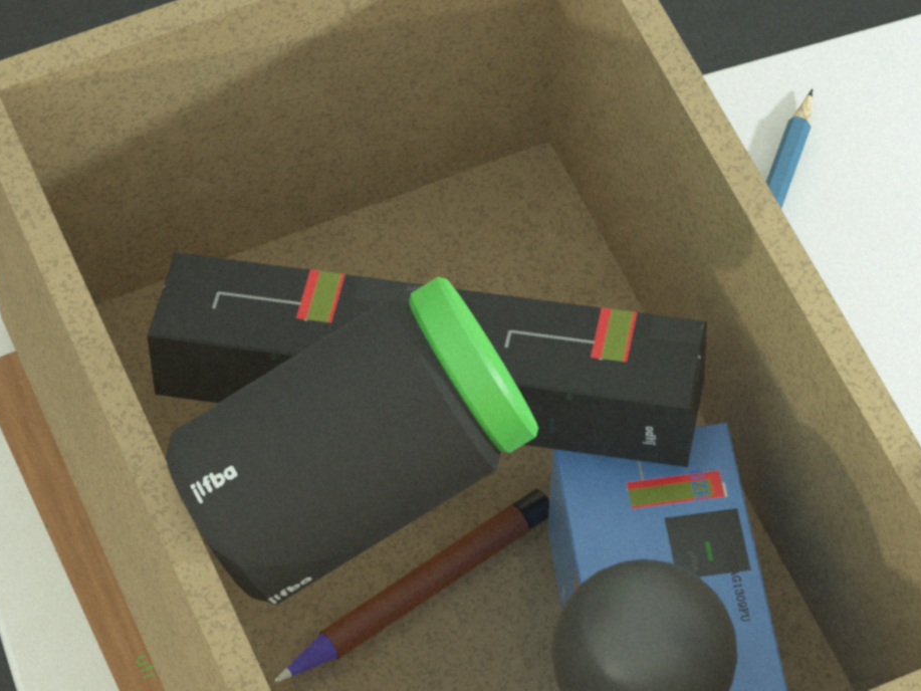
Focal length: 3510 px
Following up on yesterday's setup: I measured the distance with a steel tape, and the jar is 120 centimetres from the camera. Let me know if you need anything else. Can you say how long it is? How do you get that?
Distance = 120.0 cm, as given
Edge pixels: (200, 533), (494, 352)
Apparent size = sqrt((494 - 200)^2 + (533 - 352)^2) = 345 px
Physical size = distance * apparent size / focal length = 120.0 * 345 / 3510 = 11.8 cm
